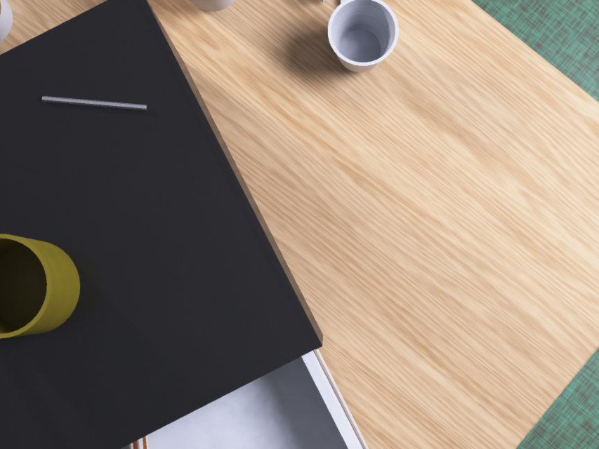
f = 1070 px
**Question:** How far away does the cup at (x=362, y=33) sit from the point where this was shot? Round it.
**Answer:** It's roughly 1.07 metres from the lens.

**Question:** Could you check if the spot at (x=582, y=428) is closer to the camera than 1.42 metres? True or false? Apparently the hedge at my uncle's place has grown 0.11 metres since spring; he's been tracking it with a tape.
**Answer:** False

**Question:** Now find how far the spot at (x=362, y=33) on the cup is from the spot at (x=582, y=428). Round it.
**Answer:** Just about 0.88 metres.

